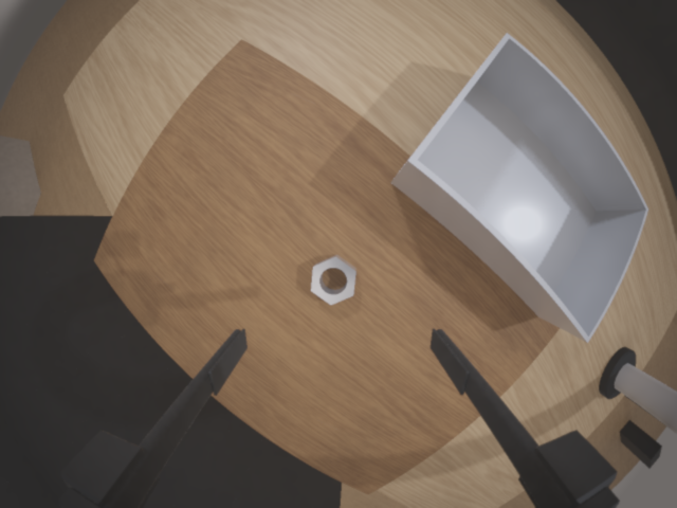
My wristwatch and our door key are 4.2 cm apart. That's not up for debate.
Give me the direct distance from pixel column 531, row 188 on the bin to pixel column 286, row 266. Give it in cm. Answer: Approximately 27.5 cm
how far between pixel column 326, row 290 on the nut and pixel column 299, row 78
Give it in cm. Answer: Approximately 22.1 cm
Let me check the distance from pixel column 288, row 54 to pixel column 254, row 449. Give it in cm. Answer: Approximately 80.7 cm
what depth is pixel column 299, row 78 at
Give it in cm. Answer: Approximately 24.5 cm
